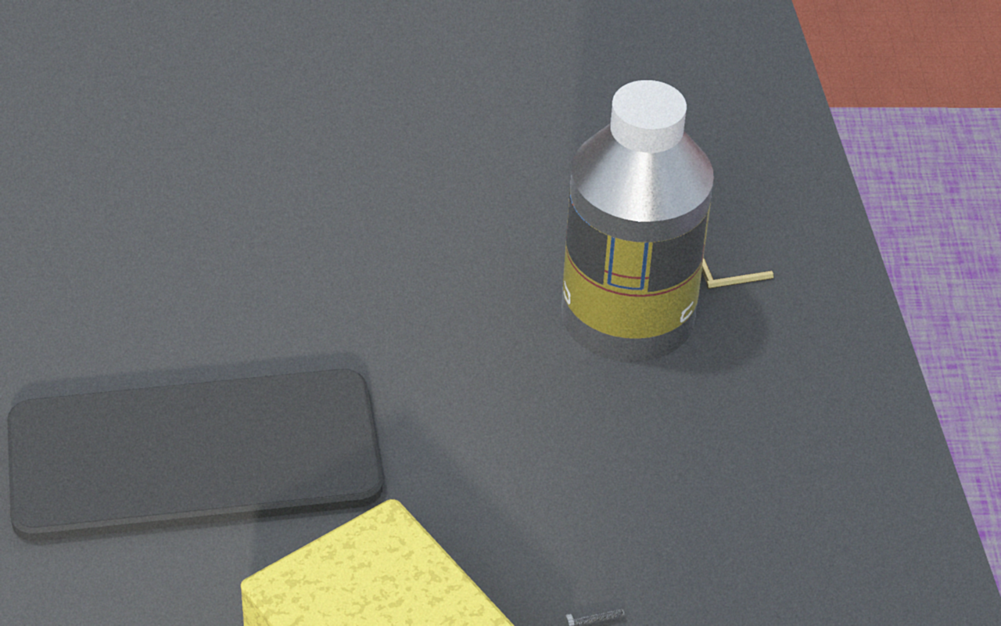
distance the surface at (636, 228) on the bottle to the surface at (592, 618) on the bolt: 6.4 inches
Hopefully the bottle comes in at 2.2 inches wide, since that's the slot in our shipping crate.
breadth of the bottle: 2.3 inches
